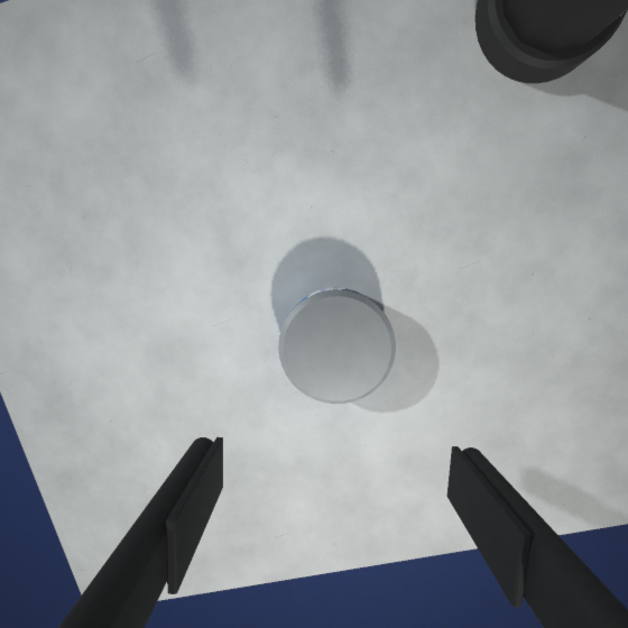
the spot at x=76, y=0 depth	22.7cm
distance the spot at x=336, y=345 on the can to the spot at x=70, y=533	31.9cm
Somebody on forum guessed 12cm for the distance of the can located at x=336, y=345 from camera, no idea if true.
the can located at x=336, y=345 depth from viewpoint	22.2cm
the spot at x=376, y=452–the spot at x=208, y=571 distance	20cm
